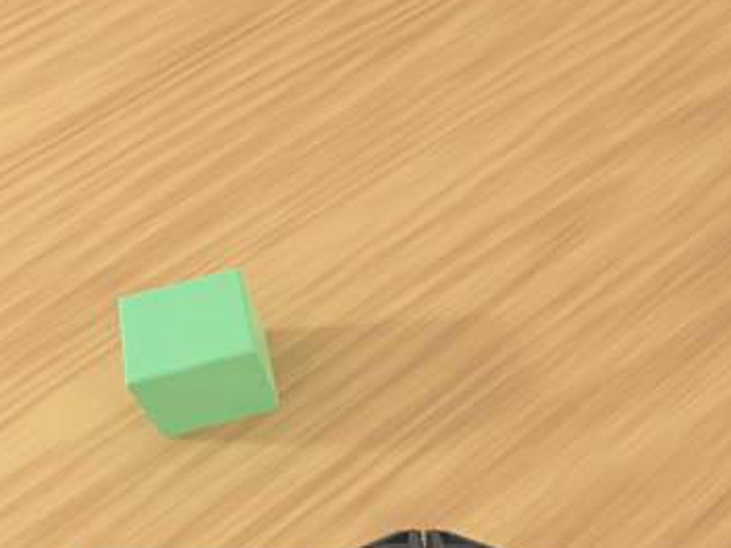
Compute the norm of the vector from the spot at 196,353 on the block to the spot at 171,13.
34.3 centimeters
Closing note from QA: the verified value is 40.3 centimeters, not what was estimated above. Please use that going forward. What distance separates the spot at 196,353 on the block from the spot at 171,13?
40.3 centimeters
